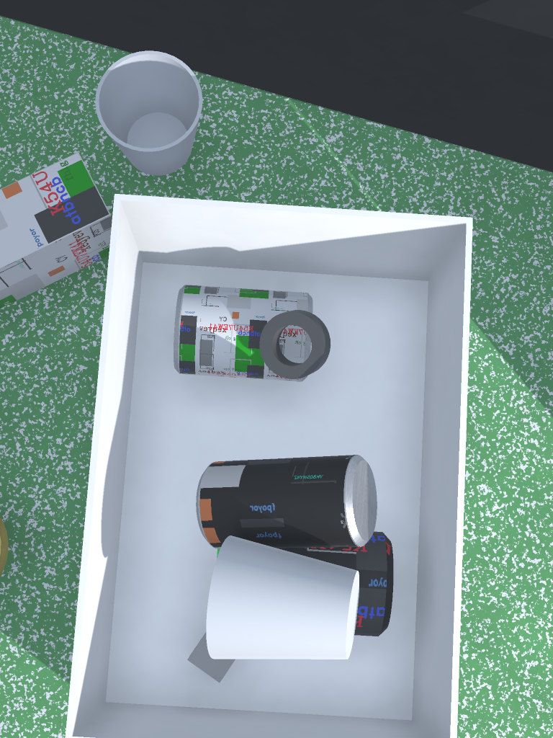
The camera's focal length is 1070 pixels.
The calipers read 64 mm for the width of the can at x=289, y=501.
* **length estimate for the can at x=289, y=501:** 133 mm
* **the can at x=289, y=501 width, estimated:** 64 mm
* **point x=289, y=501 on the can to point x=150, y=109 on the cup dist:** 397 mm
